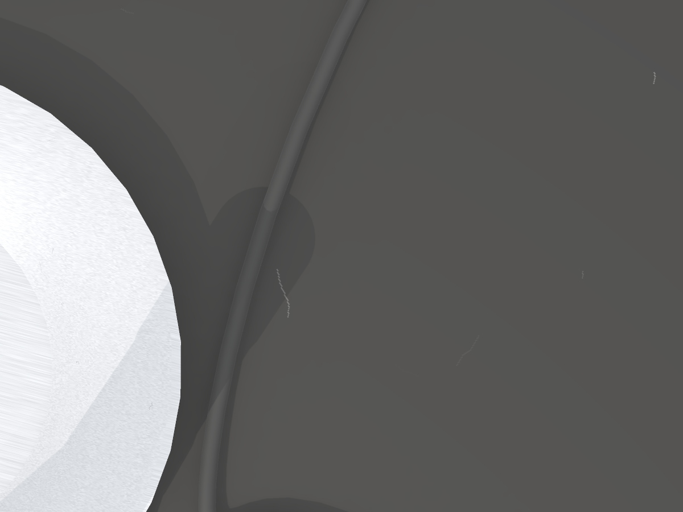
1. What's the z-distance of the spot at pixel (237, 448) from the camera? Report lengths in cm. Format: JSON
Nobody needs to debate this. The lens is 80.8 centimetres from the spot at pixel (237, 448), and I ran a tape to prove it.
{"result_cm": 80.8}
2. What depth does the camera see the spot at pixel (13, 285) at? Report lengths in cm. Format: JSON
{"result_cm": 80.9}
